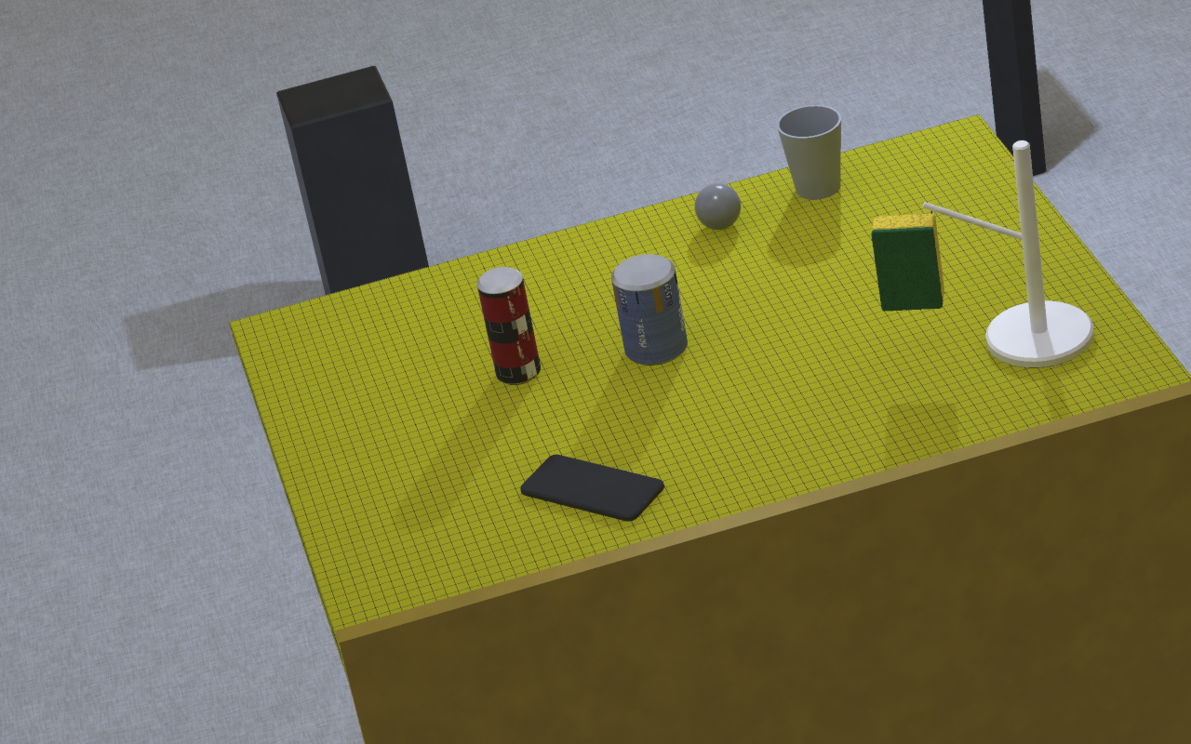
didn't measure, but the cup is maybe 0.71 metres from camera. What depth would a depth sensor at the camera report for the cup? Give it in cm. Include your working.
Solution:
Real span ~ 11.7 cm
Opposite edges: (809, 105), (809, 199)
Apparent span = 199 - 105 = 94 px
Focal length ~ 3250 px
Depth = focal length * real span / apparent span = 3250 * 11.7 / 94 = 404.5 cm
